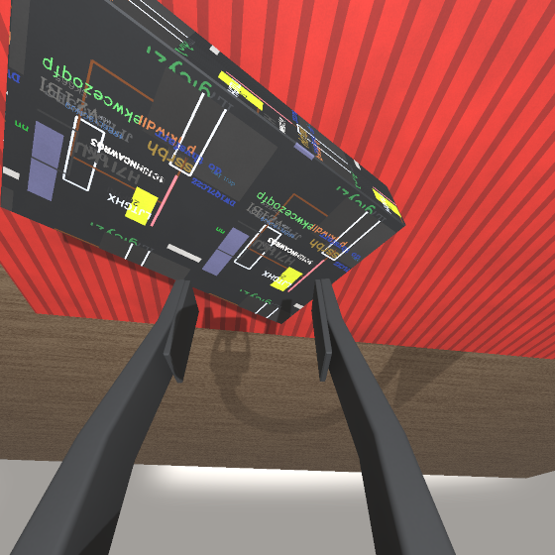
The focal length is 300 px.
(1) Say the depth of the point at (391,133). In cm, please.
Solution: 18.9 cm
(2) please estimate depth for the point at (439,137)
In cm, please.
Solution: 19.1 cm
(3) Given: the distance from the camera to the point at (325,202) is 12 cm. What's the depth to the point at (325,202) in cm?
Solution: 12 cm
